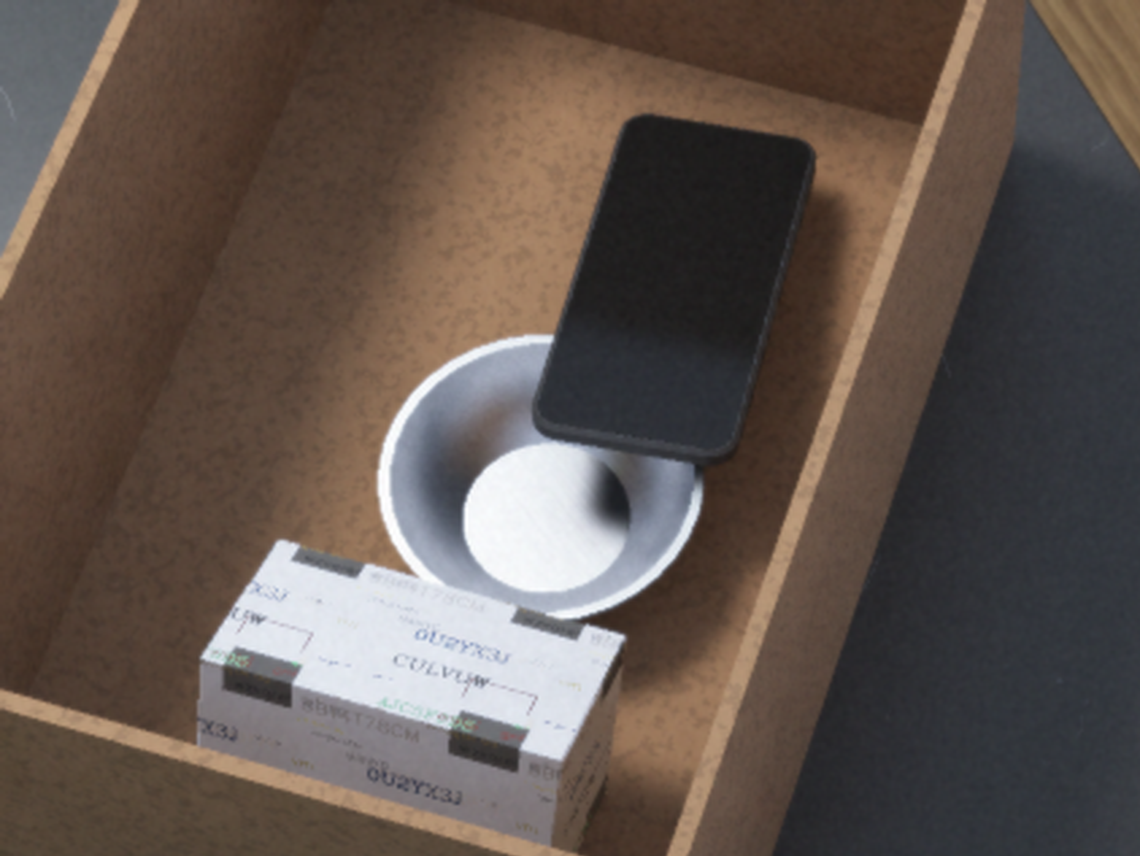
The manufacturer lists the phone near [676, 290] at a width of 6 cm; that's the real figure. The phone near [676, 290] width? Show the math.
Physical size ≈ 6.0 cm (your figure)
Answer: 6.0 cm
